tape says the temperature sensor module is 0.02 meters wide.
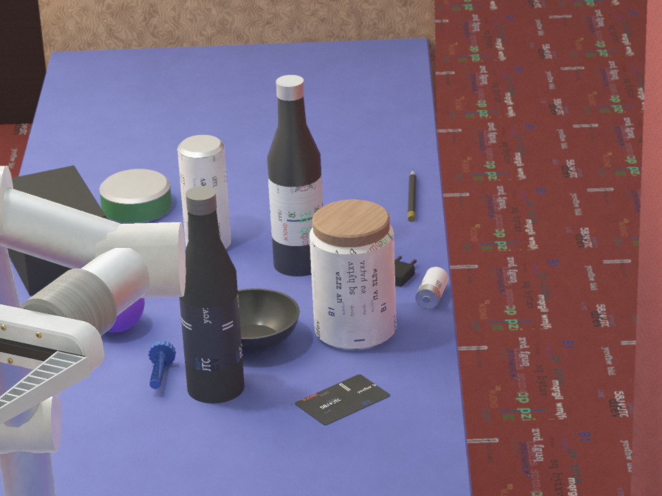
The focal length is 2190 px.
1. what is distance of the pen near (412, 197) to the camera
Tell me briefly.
Around 2.62 meters.
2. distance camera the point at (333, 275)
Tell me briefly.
2.29 meters or so.
